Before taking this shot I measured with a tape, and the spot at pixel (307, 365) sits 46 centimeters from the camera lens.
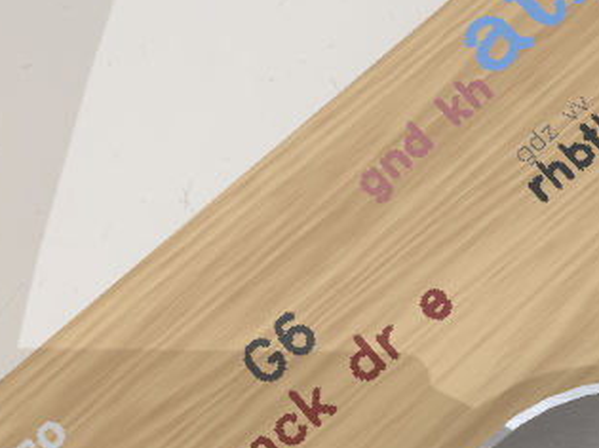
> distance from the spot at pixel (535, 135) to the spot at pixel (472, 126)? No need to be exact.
I get 2 centimeters.
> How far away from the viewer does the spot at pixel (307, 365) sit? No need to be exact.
From what you told me, 46 centimeters.
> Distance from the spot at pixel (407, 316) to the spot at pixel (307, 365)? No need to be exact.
It comes to 4 centimeters.
